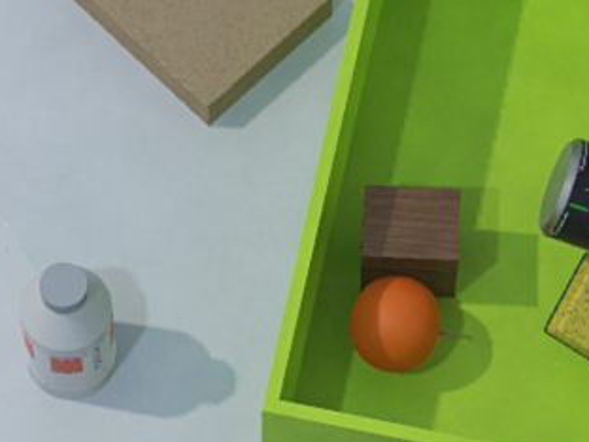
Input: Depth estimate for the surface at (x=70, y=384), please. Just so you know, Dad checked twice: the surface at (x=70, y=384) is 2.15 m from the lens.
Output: 2.15 m
